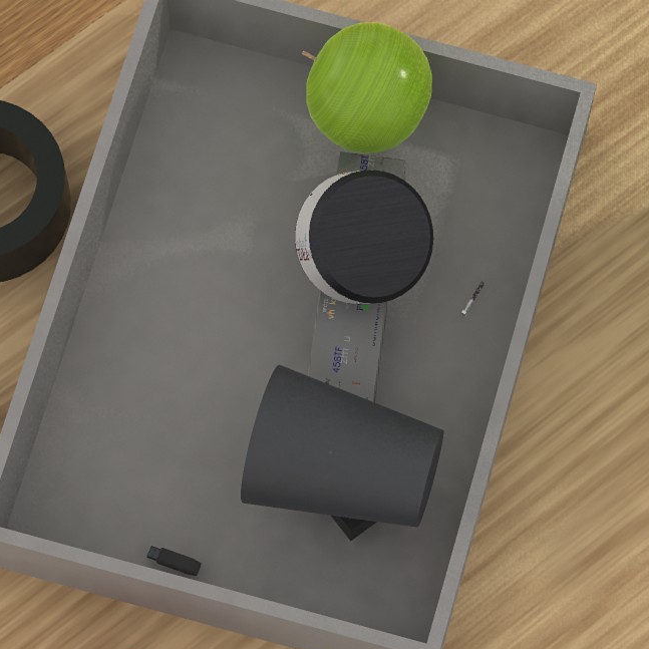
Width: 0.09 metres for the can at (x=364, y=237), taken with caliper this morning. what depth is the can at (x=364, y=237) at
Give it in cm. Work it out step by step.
Actual size = 9.0 cm (your figure)
Edges: (295, 236), (432, 236)
Apparent size = 432 - 295 = 137 px
Focal length: about 2830 px
Depth = focal length * actual size / apparent size = 2830 * 9.0 / 137 = 185.9 cm
